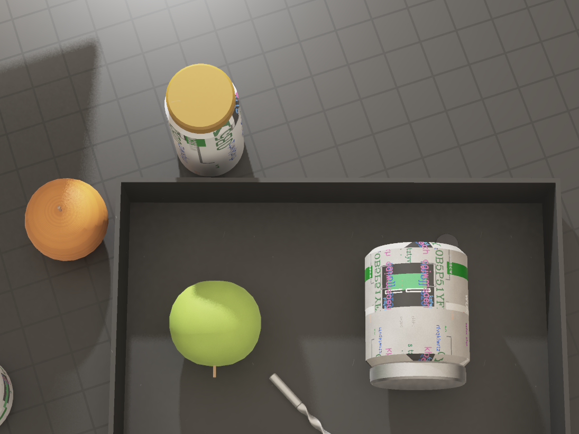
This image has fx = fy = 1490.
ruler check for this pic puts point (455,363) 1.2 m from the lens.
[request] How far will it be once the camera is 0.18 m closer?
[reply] It works out to 1.02 m.
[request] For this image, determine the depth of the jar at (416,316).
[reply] That's 1.19 m.
